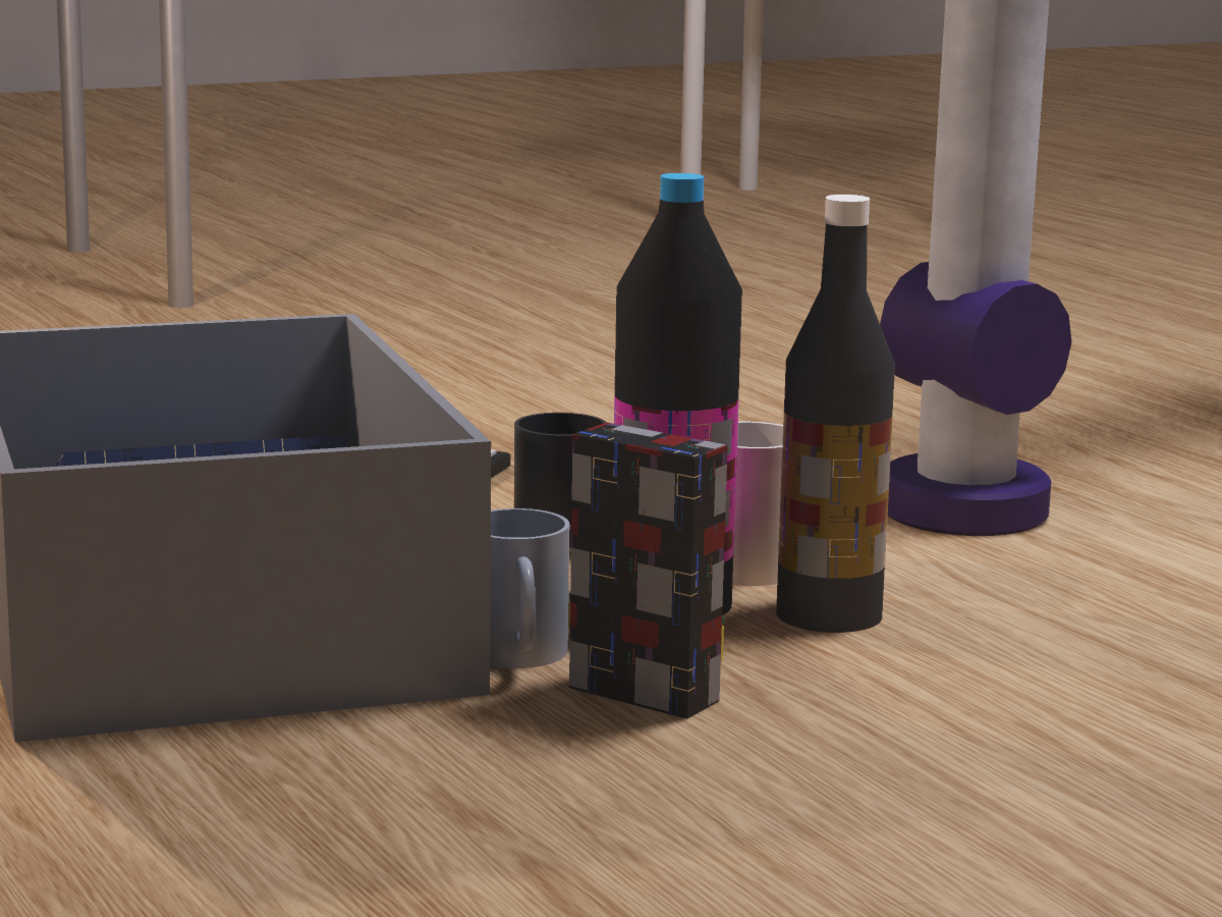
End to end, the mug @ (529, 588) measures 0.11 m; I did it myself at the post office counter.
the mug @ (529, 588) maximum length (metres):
0.11
